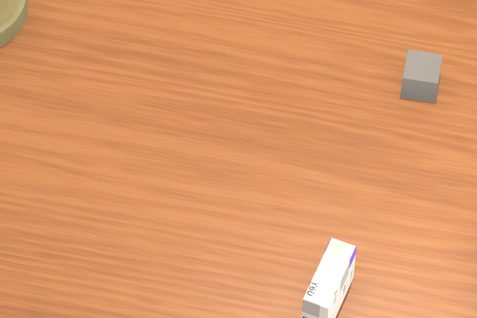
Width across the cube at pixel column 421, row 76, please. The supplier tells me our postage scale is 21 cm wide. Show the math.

Distance: about 259.4 cm
Edge pixels: (403, 73), (439, 78)
Apparent size = sqrt((439 - 403)^2 + (78 - 73)^2) = 36 px
Focal length: about 2300 px
Actual size = distance * apparent size / focal length = 259.4 * 36 / 2300 = 4.1 cm
